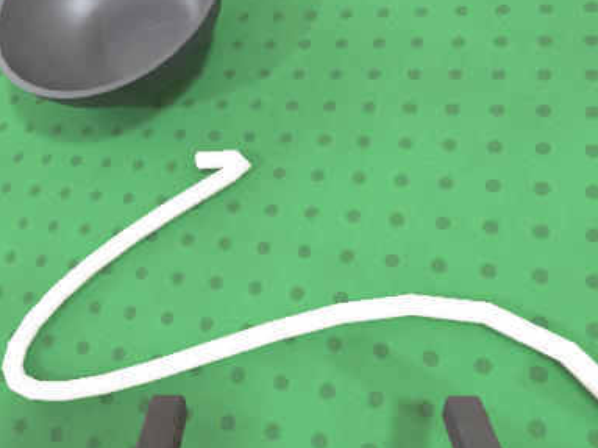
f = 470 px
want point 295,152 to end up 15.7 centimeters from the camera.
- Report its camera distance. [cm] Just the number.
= 18.1
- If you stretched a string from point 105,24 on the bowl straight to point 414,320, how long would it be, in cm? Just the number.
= 19
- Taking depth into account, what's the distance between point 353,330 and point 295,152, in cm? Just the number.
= 7.1
